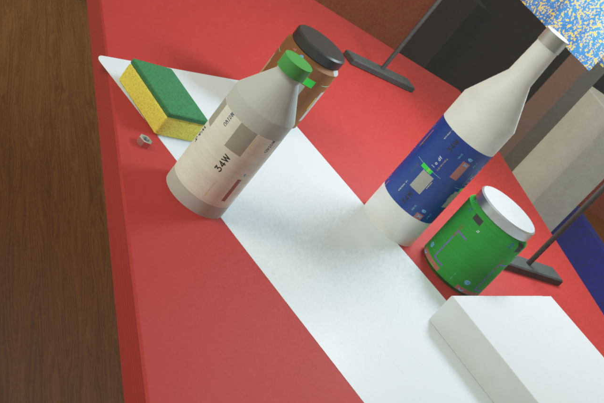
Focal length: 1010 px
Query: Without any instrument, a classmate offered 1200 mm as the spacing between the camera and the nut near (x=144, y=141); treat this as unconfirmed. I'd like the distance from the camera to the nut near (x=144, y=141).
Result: 974 mm
